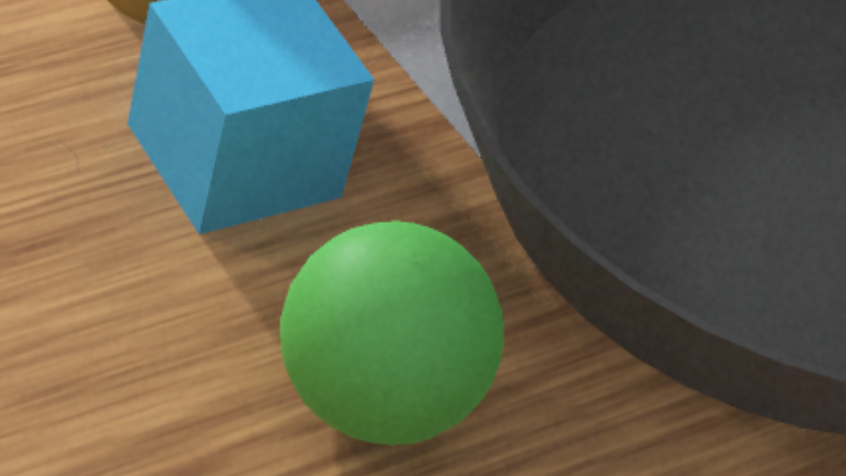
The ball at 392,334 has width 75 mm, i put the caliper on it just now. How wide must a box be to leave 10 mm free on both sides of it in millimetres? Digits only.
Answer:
95
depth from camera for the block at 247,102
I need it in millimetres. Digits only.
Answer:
895
